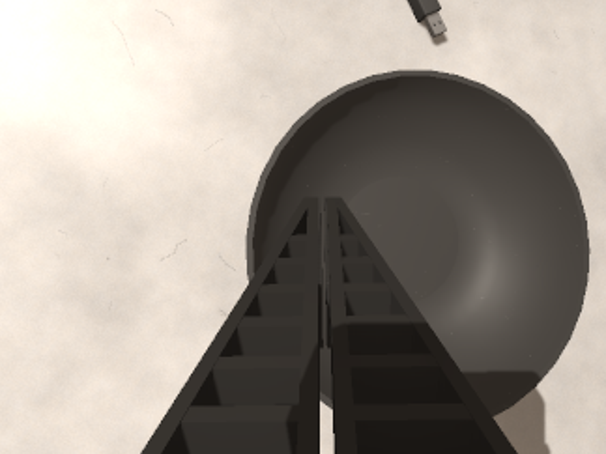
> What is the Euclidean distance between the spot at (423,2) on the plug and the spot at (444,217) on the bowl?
Close to 0.12 metres.
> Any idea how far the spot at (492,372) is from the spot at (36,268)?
The distance is about 0.229 metres.
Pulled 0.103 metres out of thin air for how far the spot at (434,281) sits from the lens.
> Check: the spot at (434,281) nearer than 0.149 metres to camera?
no
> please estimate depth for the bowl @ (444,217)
The bowl @ (444,217) sits about 0.284 metres away.
